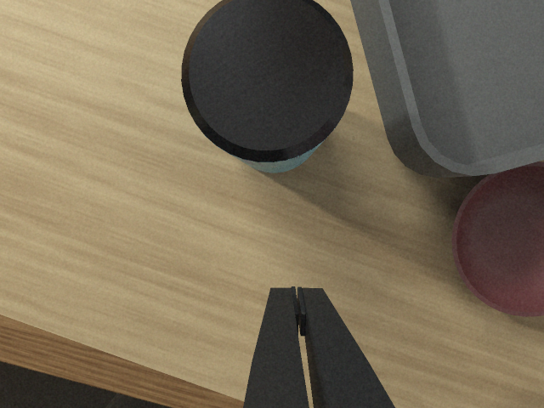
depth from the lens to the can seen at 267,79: 13.3 cm
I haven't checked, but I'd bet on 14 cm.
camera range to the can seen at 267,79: 13.3 cm
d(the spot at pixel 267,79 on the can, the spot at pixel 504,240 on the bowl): 21.4 cm
